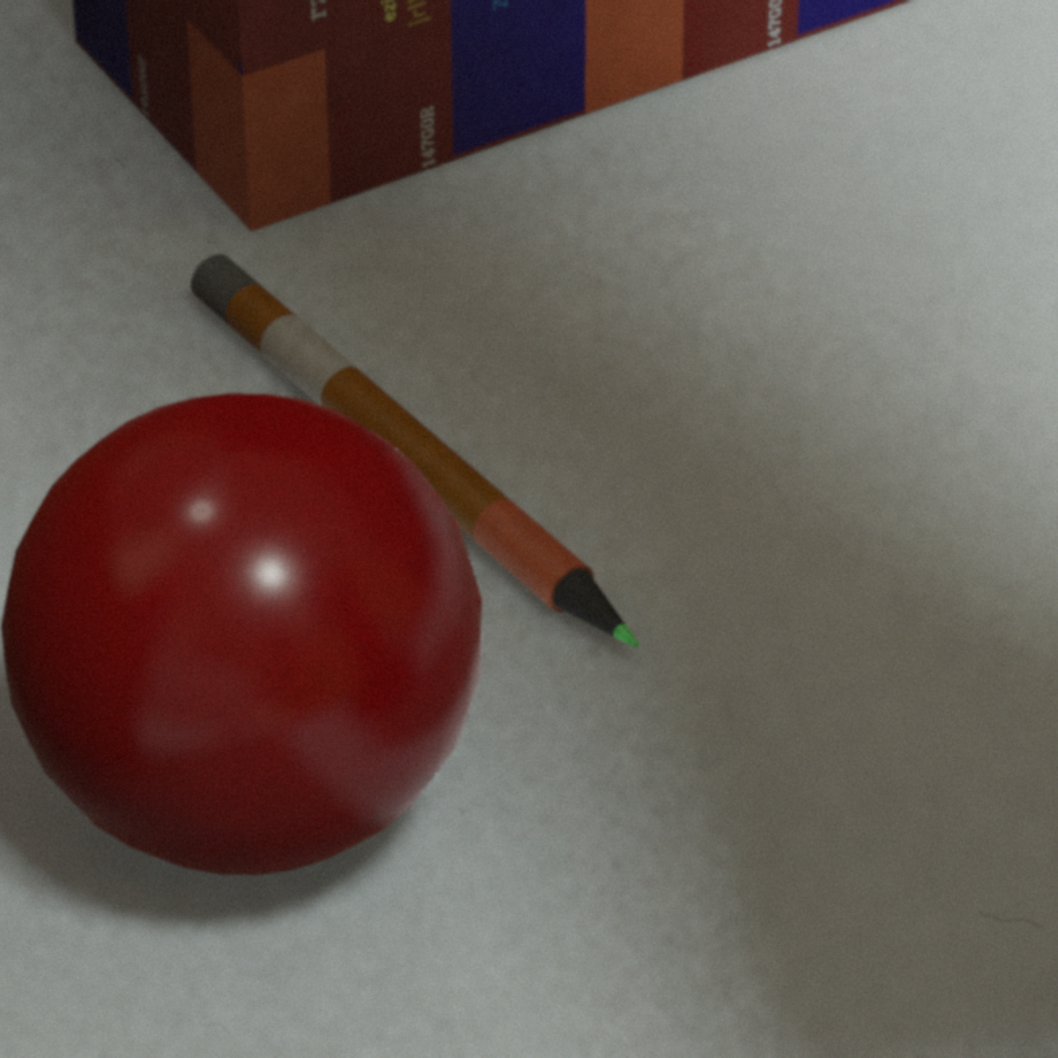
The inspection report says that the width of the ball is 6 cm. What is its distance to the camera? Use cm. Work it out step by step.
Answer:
Real size = 6.0 cm, as given
Edge pixels: (2, 634), (481, 634)
Size in pixels = 481 - 2 = 479 px
Focal length ≈ 4690 px
Depth = focal length * real size / size in pixels = 4690 * 6.0 / 479 = 58.7 cm
